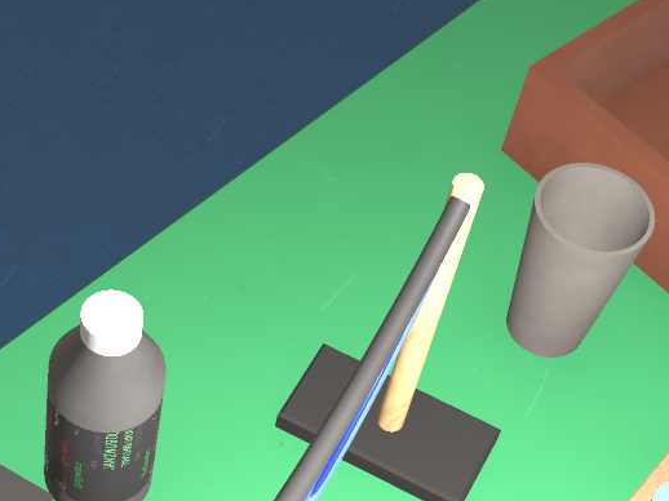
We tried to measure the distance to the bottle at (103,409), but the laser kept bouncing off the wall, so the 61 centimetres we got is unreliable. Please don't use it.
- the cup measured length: 12 centimetres
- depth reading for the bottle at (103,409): 86 centimetres
